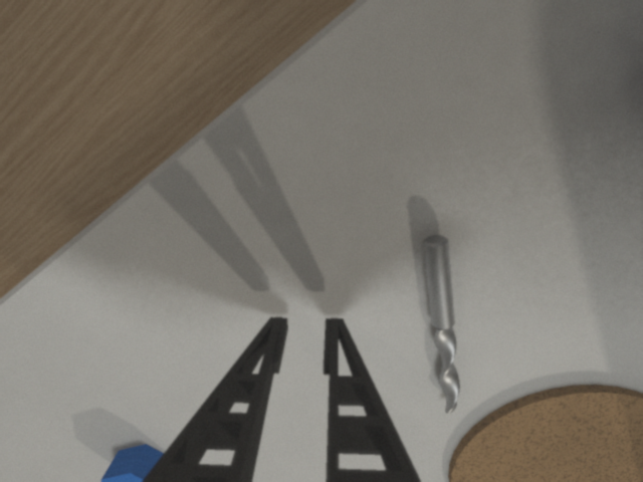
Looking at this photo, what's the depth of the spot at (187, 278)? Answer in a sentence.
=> That's 12.6 cm.
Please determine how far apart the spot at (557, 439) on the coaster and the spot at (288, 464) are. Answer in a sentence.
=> It's about 11.5 cm.
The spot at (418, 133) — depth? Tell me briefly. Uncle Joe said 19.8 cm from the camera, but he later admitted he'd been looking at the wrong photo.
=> Approximately 10.3 cm.
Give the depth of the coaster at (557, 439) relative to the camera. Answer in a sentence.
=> The depth is 14.5 cm.
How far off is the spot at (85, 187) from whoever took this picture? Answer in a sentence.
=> It's about 103.9 cm away.
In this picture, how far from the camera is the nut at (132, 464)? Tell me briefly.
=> 15.2 cm from the camera.
